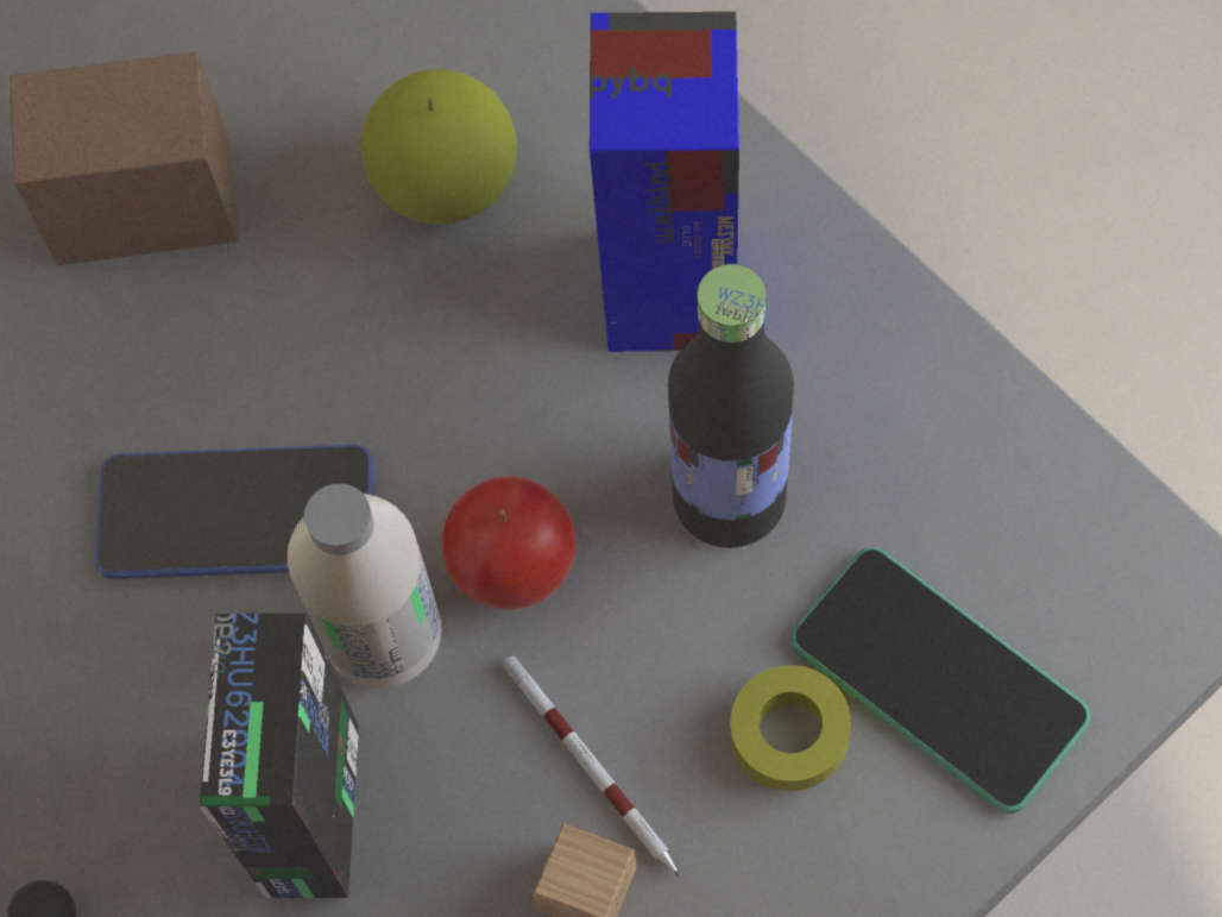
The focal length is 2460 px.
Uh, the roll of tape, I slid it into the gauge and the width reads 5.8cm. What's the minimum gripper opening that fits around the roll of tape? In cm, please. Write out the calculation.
Actual size ≈ 5.8 cm, as given
So the width is 5.8 cm.
